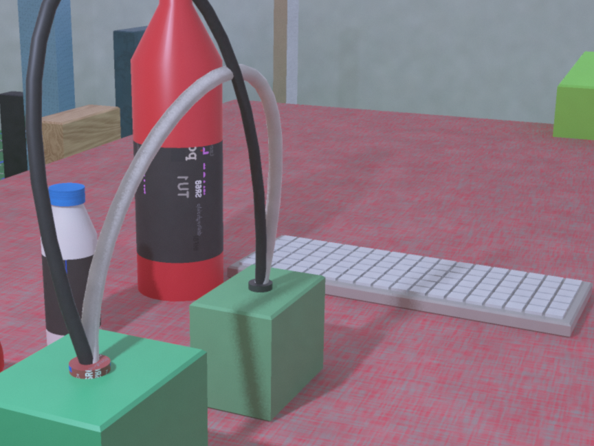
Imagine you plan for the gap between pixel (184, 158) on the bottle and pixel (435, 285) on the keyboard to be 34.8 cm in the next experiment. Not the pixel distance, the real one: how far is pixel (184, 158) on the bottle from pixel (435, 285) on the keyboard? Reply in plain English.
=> Estimated: 28.2 cm.
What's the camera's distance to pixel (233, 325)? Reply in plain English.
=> Roughly 70.8 cm from the viewpoint.
